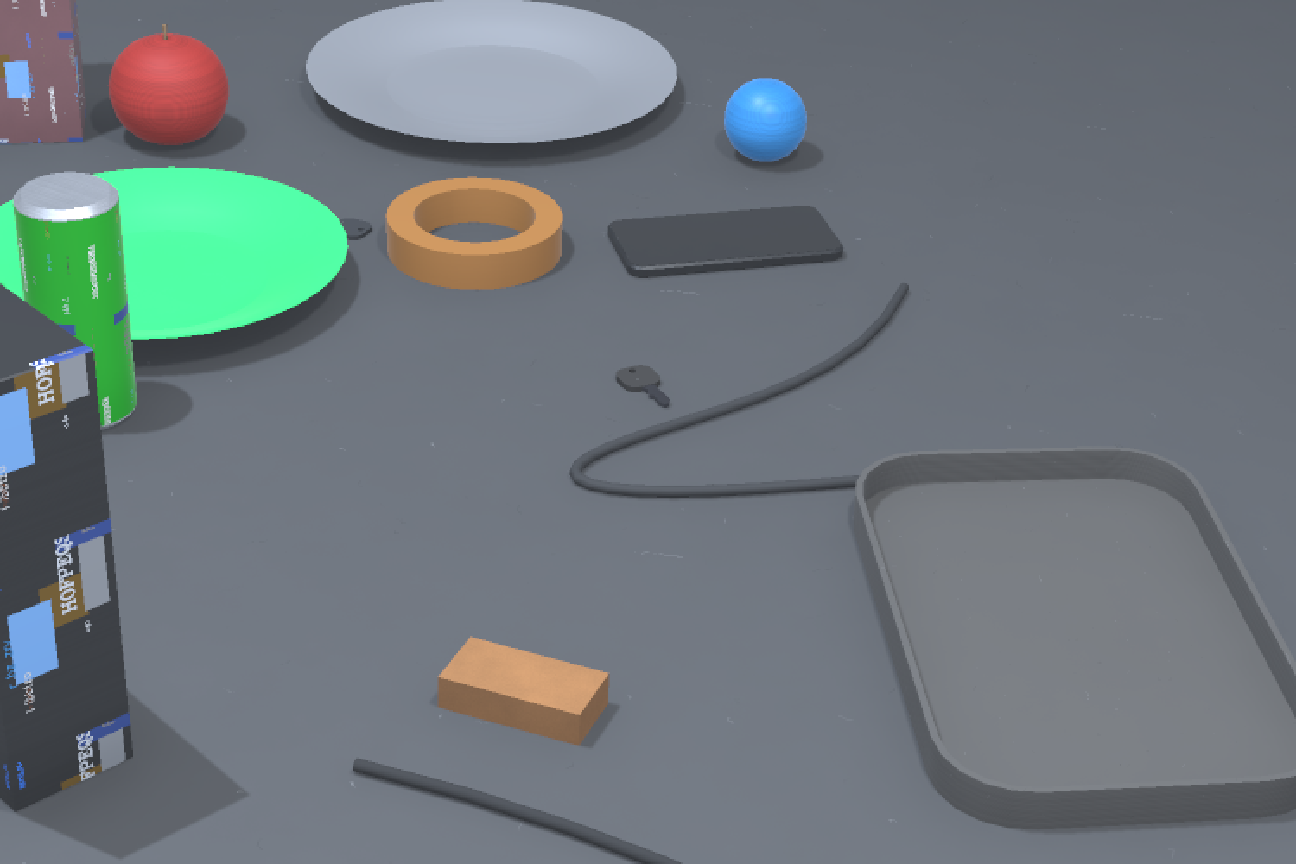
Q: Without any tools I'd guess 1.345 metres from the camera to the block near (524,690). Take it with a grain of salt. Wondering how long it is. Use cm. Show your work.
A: Depth ≈ 112.5 cm
Edge pixels: (444, 668), (600, 711)
Apparent size = √((600 − 444)² + (711 − 668)²) = 162 px
Focal length ≈ 2430 px
Real size = depth × apparent size ÷ focal length = 112.5 × 162 ÷ 2430 = 7.5 cm
